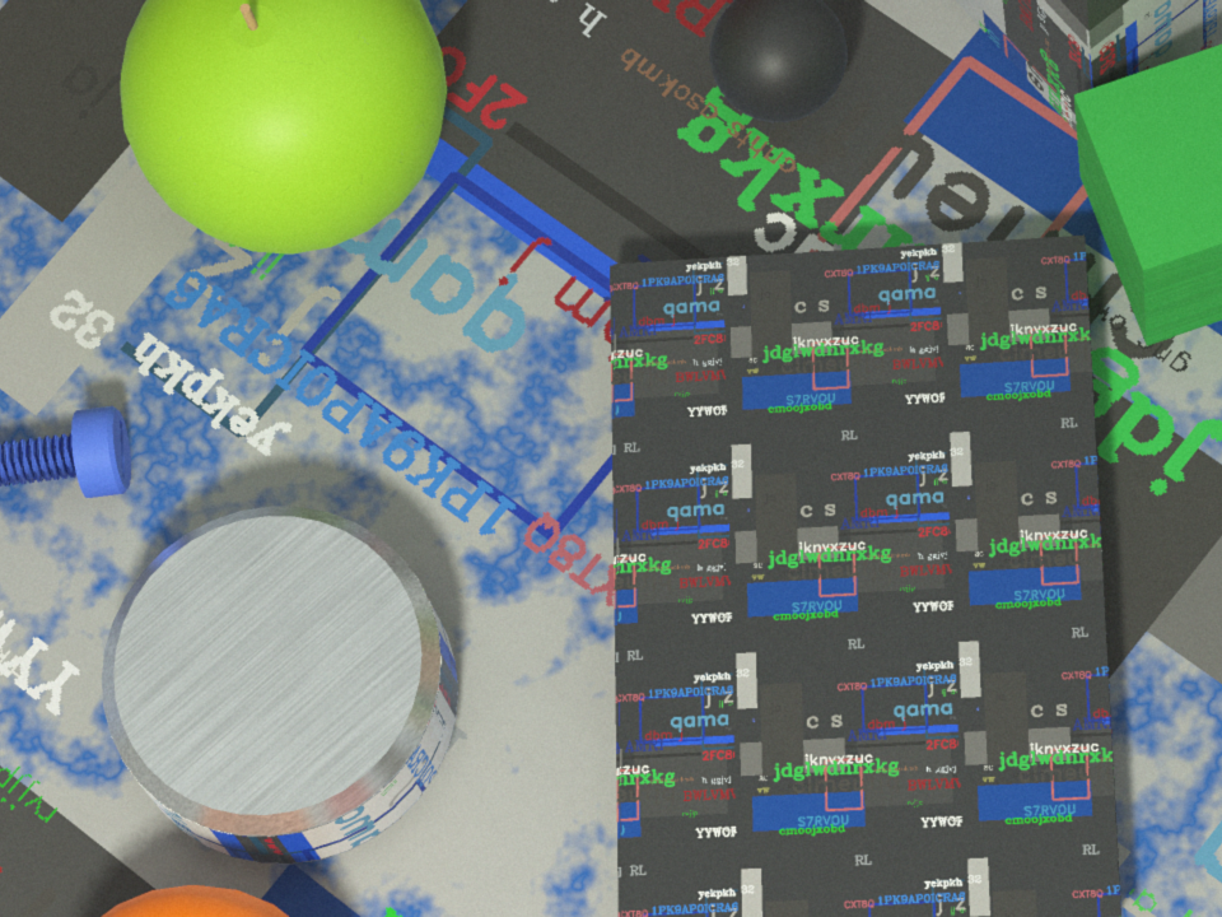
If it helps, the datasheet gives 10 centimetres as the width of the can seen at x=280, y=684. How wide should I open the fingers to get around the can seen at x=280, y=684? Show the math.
Physical size ≈ 10.0 cm (your figure)
So the width is 10.0 cm.
